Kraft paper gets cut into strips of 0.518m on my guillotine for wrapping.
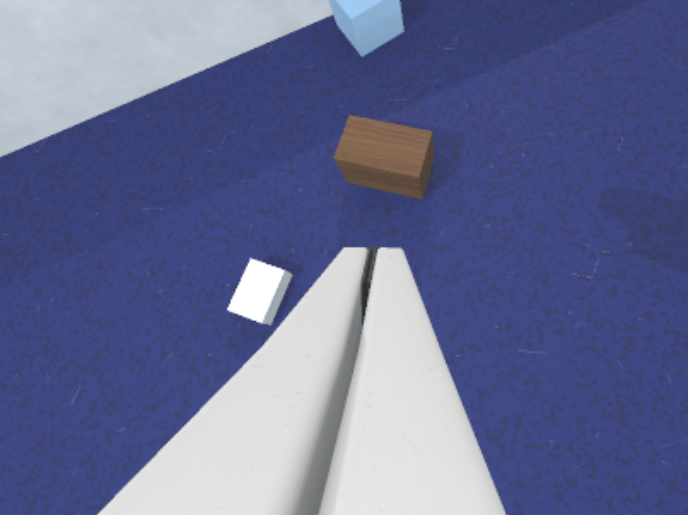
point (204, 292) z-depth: 0.419m
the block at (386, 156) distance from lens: 0.347m
